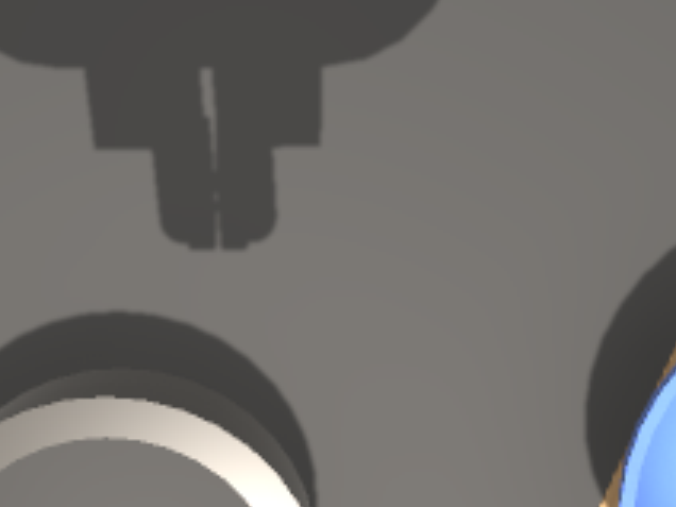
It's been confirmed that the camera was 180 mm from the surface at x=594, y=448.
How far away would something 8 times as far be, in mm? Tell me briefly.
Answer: It works out to 1440 mm.
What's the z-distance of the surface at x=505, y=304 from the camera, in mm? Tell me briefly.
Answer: It's 175 mm away.
